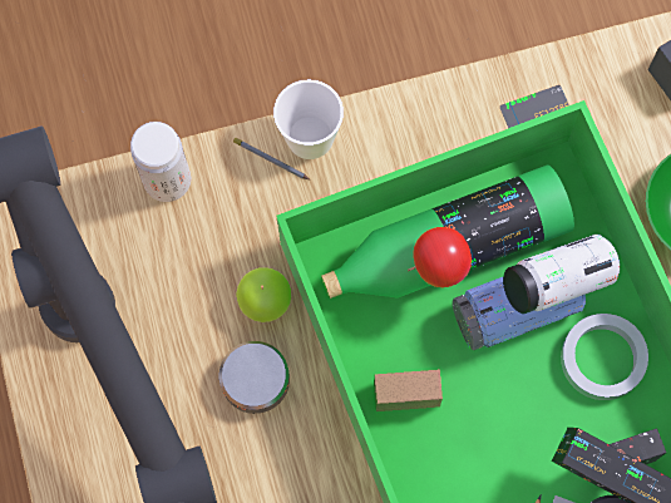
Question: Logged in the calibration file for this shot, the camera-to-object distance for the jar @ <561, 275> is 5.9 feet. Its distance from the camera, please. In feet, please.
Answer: 5.9 feet

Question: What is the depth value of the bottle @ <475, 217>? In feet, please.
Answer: 6.2 feet

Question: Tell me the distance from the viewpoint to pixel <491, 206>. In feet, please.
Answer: 6.2 feet

